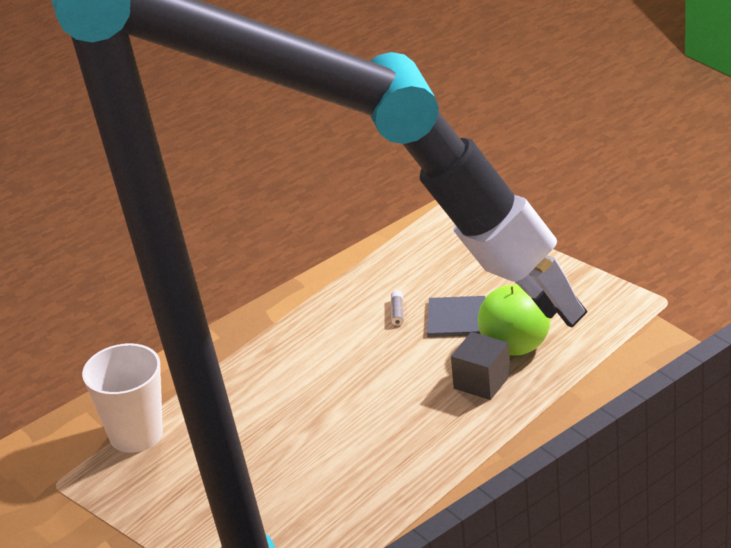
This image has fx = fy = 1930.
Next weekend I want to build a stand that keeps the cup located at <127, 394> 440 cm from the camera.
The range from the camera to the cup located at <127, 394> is 203 cm.
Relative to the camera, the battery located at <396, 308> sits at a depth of 223 cm.
